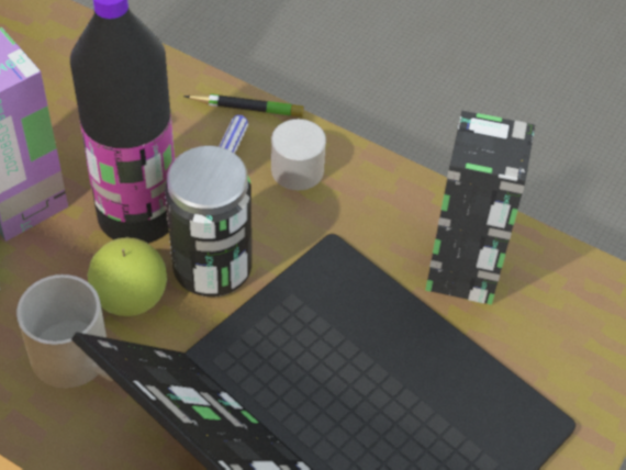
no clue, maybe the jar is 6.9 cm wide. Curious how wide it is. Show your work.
Distance ≈ 115.0 cm
Edges: (168, 221), (250, 221)
Size in pixels = 250 − 168 = 82 px
Focal length ≈ 1210 px
Physical size = distance × size in pixels ÷ focal length = 115.0 × 82 ÷ 1210 = 7.8 cm
